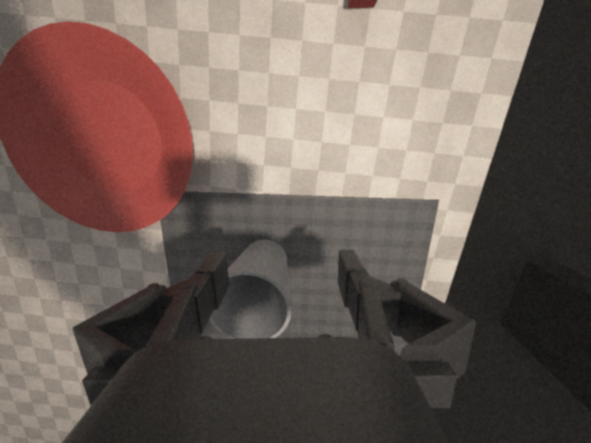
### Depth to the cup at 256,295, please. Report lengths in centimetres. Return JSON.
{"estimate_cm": 27.1}

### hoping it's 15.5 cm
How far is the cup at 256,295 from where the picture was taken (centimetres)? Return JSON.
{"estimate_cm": 27.1}

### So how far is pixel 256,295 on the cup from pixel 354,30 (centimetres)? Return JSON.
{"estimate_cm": 26.7}

